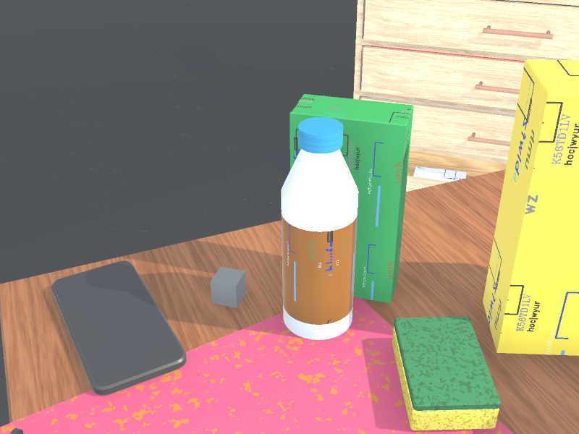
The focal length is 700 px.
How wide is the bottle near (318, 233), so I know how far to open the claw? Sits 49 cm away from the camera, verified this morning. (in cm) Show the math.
Distance from the camera = 49.0 cm (from the question)
Opposite edges: (281, 228), (356, 228)
Size in pixels = 356 − 281 = 75 px
Physical size = distance from the camera × size in pixels ÷ focal length = 49.0 × 75 ÷ 700 = 5.2 cm
